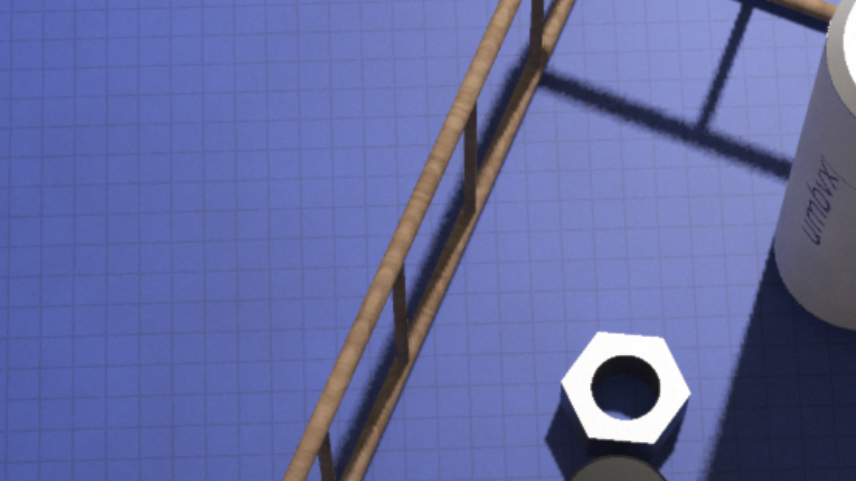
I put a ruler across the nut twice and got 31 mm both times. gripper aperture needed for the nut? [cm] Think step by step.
True size = 3.1 cm (from the question)
Answer: 3.1 cm
